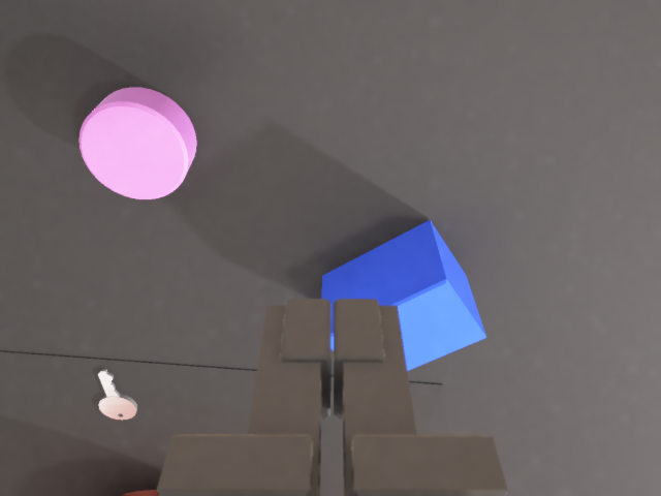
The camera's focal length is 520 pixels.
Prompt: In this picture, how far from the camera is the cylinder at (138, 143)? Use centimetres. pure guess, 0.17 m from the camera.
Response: 22.9 centimetres

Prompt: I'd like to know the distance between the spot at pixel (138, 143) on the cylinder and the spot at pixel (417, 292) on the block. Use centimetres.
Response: 14.1 centimetres

